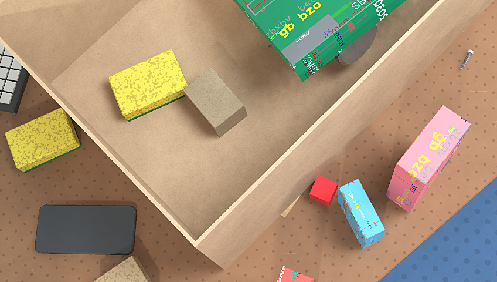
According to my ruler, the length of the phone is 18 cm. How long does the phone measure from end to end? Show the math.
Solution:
Actual span = 18.0 cm (as stated)
No estimate is needed, so the answer is 18.0 cm.
